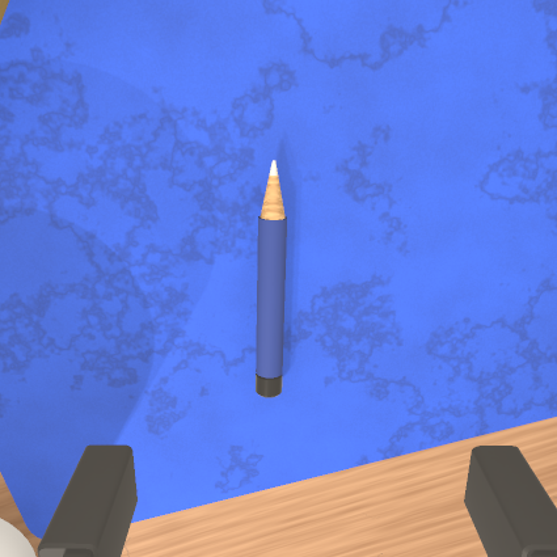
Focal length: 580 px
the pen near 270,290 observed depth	22cm
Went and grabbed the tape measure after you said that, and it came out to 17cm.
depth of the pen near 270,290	17cm
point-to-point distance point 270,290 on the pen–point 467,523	12cm
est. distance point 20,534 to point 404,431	14cm
